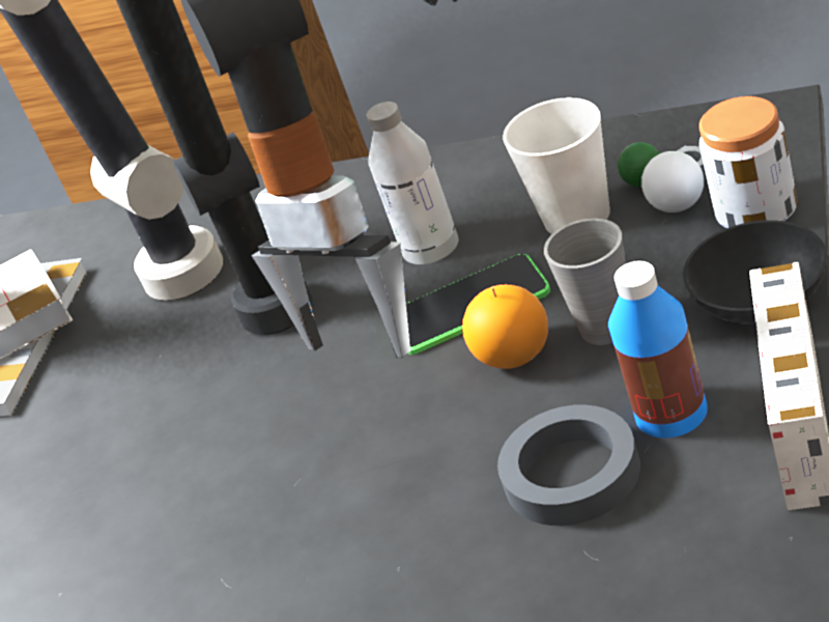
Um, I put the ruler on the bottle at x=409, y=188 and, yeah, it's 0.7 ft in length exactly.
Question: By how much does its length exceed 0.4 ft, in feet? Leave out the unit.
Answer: 0.3

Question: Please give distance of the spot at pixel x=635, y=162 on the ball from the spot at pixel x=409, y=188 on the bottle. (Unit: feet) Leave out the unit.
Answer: 0.9

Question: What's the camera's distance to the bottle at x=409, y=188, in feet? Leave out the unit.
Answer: 6.4

